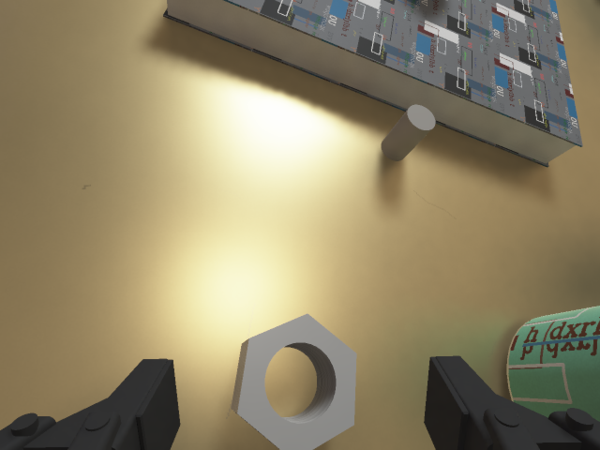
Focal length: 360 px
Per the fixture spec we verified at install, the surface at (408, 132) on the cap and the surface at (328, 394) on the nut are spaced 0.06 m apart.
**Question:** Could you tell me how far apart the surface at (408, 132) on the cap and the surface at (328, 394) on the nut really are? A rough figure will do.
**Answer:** 0.06 m

